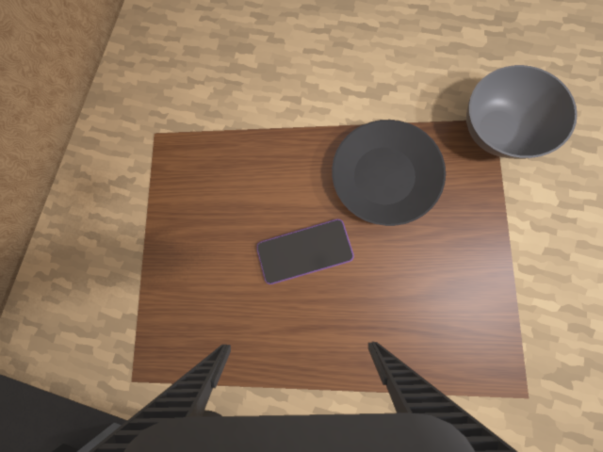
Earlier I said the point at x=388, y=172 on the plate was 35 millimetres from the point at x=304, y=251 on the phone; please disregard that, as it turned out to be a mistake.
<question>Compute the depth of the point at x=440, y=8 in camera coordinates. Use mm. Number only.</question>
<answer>444</answer>
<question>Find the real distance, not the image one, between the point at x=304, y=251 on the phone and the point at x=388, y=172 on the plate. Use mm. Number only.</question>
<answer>192</answer>
